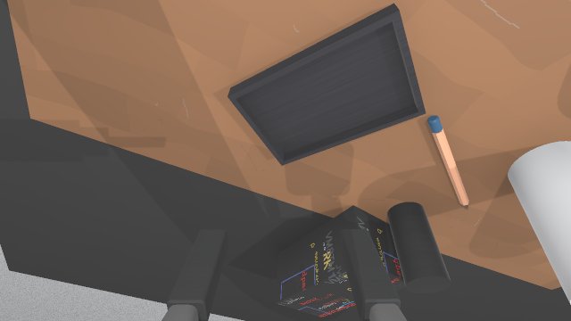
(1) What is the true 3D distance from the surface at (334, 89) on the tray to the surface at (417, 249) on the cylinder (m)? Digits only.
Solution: 0.143
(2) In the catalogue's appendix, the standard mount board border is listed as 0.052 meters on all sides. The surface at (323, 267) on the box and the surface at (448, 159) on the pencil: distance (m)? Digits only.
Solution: 0.137
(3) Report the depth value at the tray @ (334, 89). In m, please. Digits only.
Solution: 0.175
